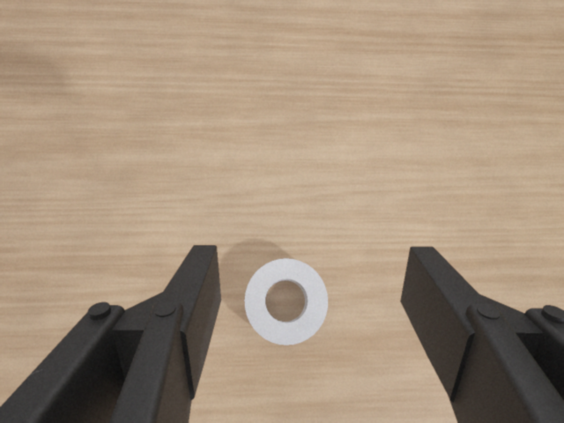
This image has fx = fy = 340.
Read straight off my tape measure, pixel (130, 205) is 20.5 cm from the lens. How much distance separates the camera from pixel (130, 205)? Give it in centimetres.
20.5
